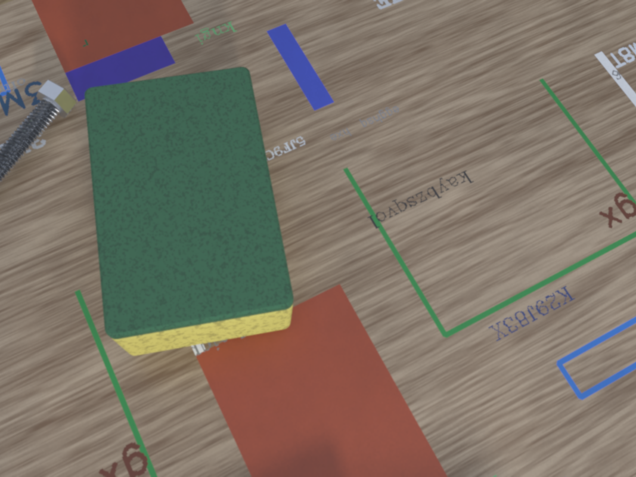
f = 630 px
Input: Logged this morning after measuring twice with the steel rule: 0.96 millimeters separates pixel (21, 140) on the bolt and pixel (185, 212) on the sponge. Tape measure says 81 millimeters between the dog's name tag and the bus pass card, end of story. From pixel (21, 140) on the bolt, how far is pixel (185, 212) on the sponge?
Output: 0.96 millimeters can't be right. It looks like about 97 millimeters.
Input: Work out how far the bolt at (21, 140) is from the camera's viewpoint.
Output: ~278 millimeters
